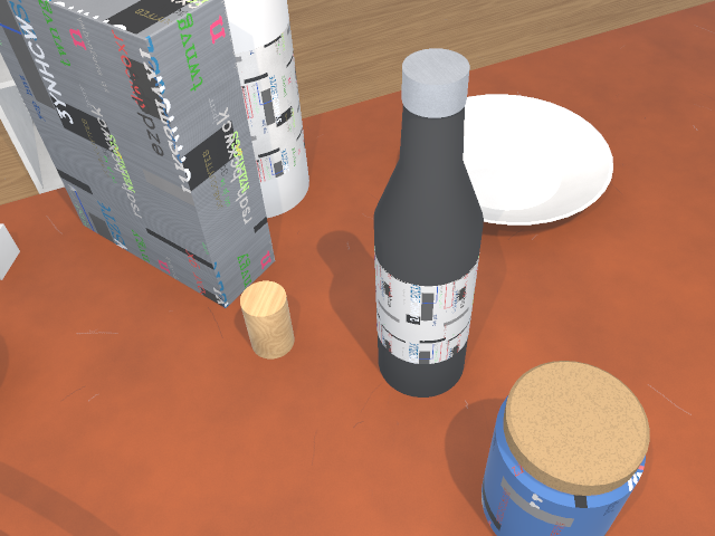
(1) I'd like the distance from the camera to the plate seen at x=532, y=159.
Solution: Its depth is about 23.9 inches.
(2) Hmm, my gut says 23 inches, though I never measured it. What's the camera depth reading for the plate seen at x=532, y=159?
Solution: The camera is 23.9 inches from the plate seen at x=532, y=159.
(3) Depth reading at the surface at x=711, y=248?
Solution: 20.9 inches from the camera.
